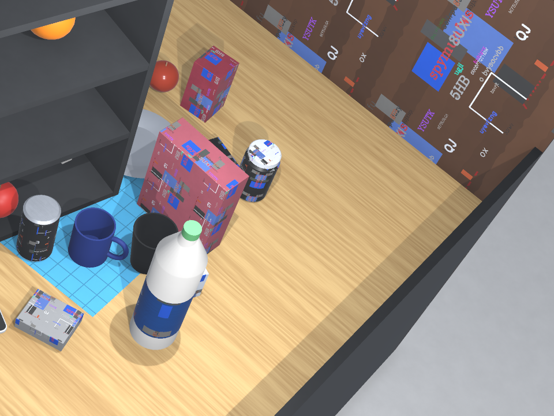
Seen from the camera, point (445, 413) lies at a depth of 2.7 m.
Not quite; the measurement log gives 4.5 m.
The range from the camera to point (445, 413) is 4.5 m.
